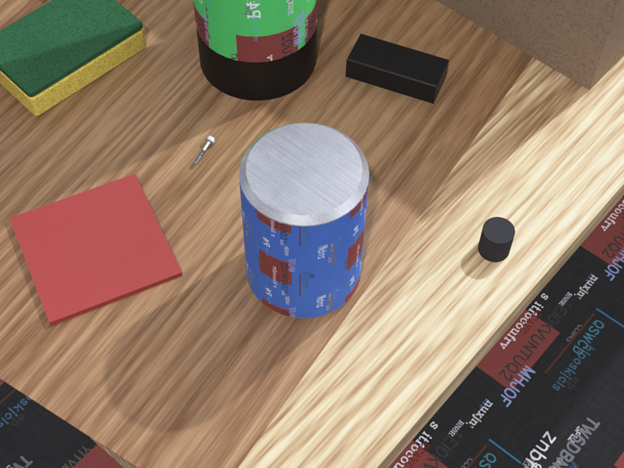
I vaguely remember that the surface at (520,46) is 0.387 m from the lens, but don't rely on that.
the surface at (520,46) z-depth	0.806 m
